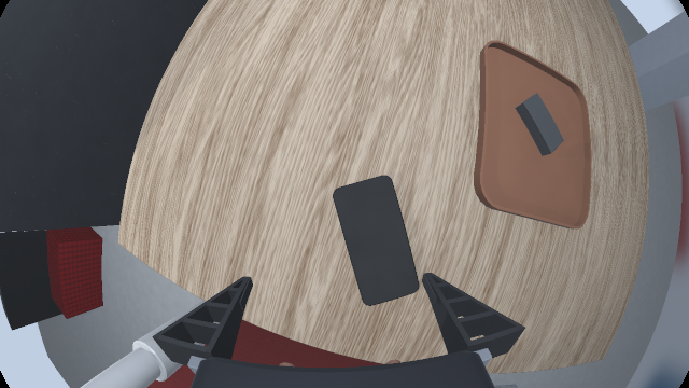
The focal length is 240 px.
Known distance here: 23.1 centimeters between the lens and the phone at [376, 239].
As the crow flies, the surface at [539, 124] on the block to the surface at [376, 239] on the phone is 24 centimeters.
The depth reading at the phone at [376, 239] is 23.1 centimeters.
